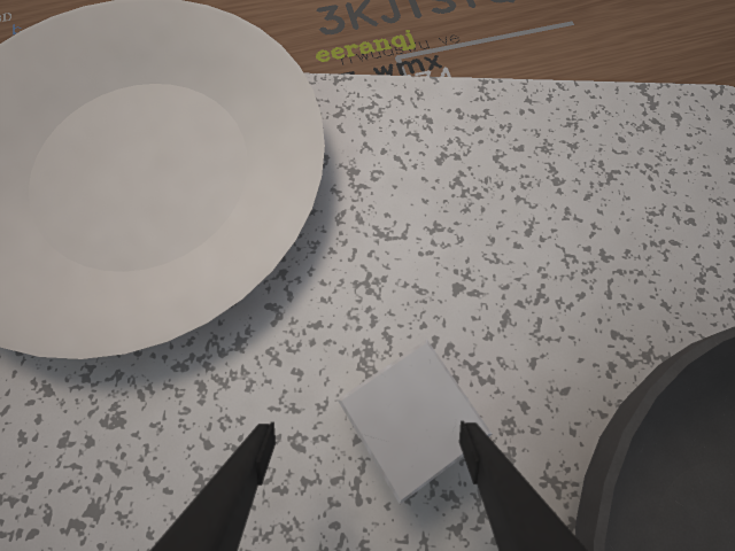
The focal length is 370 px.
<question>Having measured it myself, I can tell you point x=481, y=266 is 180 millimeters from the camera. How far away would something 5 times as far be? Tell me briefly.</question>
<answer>It works out to 900 millimeters.</answer>
